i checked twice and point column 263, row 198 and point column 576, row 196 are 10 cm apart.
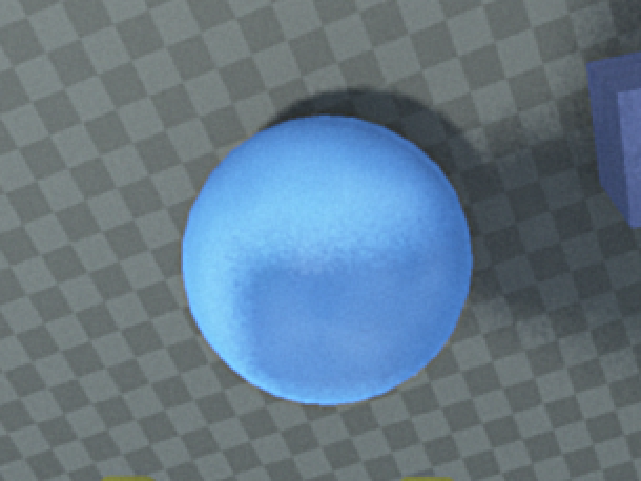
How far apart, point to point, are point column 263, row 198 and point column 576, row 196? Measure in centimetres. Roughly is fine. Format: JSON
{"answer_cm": 10}
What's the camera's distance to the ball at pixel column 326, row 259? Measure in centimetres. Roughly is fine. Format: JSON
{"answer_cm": 19}
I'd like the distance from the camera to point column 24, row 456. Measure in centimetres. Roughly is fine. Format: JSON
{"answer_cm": 30}
